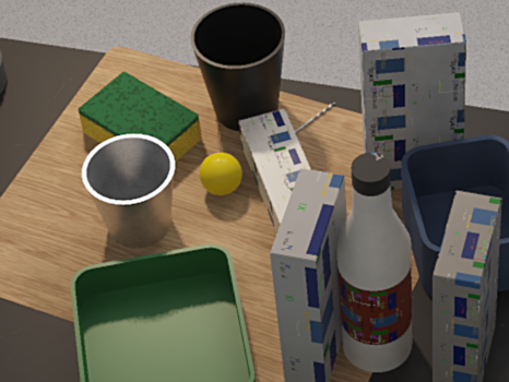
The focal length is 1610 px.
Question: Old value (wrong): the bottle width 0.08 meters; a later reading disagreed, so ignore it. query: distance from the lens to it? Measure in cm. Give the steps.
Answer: Real size ≈ 5.8 cm
Endpoints: (338, 264), (411, 260)
Apparent size = √((411 - 338)² + (264 - 260)²) = 73 px
Depth = focal length × real size / apparent size = 1610 × 5.8 / 73 = 127.9 cm
